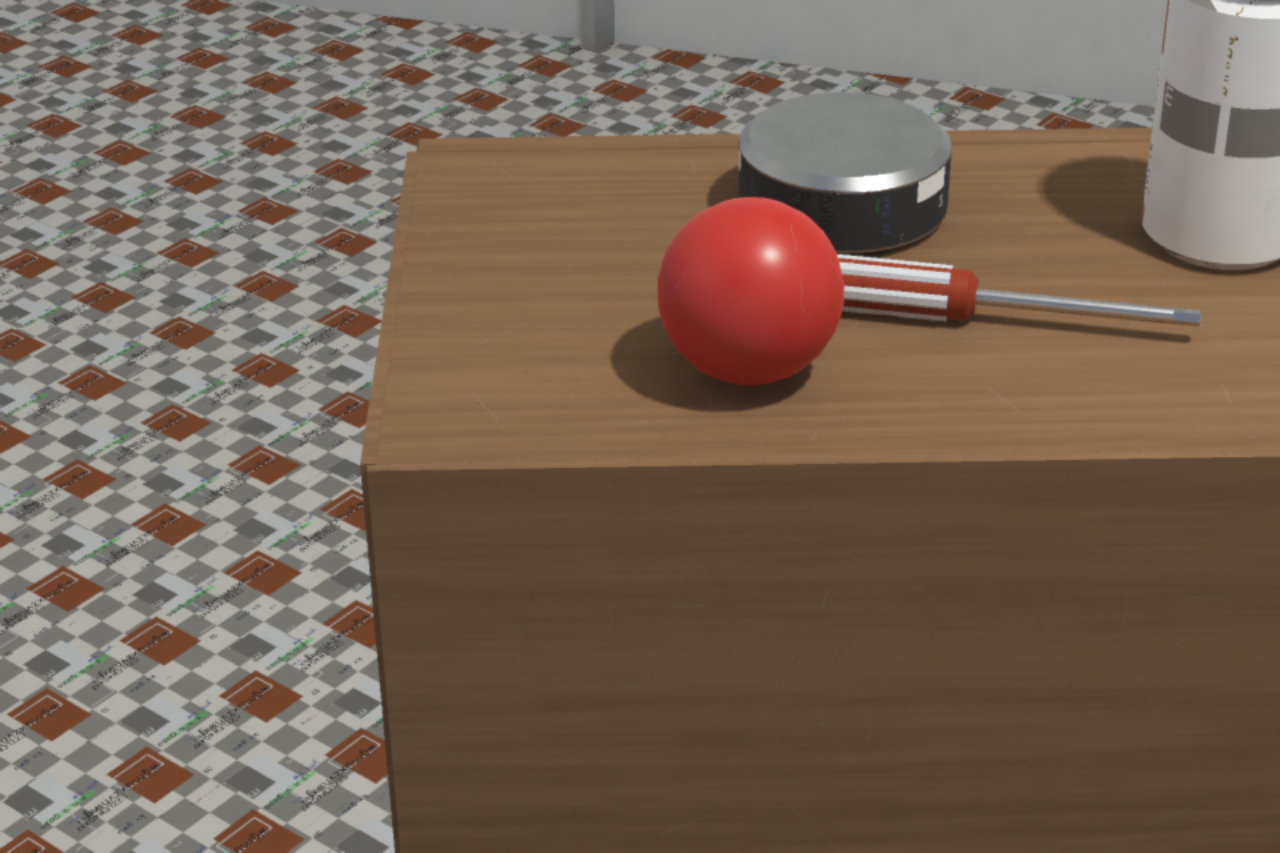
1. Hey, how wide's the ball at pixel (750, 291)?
Around 0.065 metres.
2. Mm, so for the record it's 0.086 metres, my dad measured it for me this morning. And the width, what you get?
0.086 metres.
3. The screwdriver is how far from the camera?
Around 1.165 metres.
